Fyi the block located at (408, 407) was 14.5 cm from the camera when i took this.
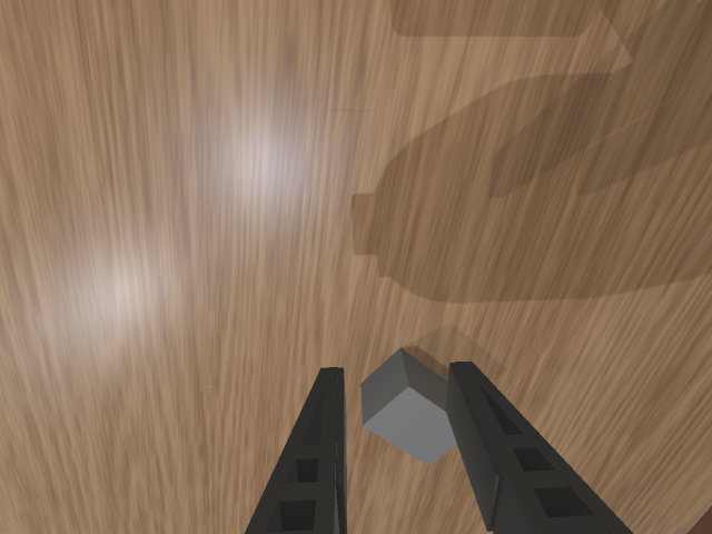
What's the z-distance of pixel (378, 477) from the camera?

roughly 19.9 cm

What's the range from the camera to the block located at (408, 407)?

14.5 cm

